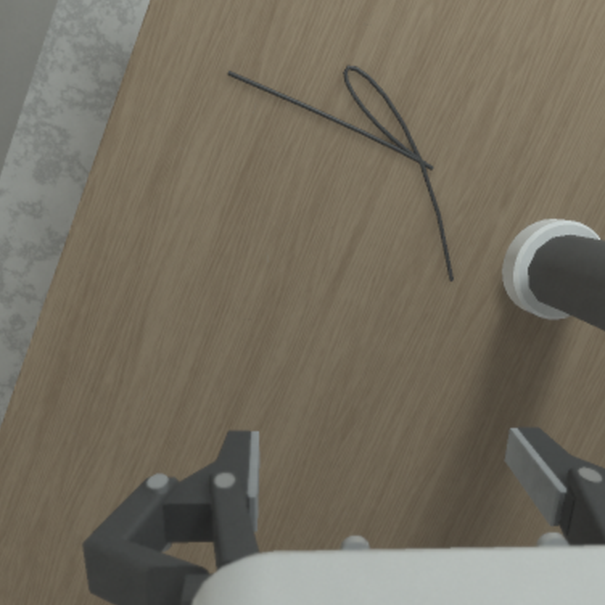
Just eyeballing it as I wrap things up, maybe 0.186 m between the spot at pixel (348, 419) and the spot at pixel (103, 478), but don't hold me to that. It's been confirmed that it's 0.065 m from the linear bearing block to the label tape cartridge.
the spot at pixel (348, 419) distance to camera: 0.453 m.
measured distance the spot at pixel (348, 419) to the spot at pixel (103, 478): 0.228 m.
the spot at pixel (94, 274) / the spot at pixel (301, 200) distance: 0.184 m.
